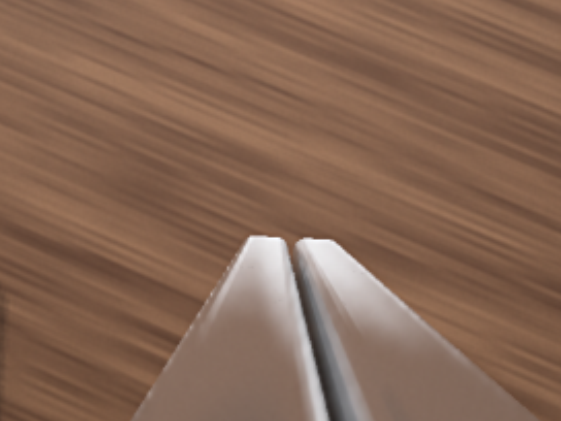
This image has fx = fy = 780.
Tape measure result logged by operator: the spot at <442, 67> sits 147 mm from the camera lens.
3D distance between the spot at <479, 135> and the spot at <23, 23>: 87 mm.
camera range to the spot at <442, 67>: 147 mm.
